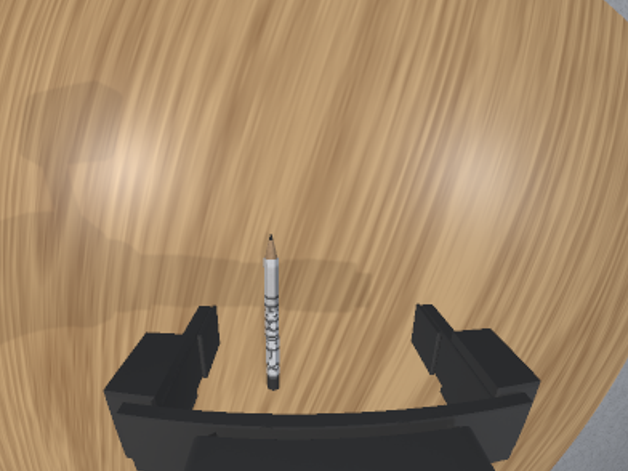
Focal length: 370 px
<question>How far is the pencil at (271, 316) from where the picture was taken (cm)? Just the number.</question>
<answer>18.8</answer>
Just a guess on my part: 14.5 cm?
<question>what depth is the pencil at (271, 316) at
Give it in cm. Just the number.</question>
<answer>18.8</answer>
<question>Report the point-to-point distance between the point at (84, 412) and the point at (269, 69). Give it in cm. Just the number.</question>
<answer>26</answer>
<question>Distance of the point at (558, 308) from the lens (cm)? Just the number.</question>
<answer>20.9</answer>
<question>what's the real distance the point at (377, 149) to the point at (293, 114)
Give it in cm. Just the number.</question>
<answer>4.5</answer>
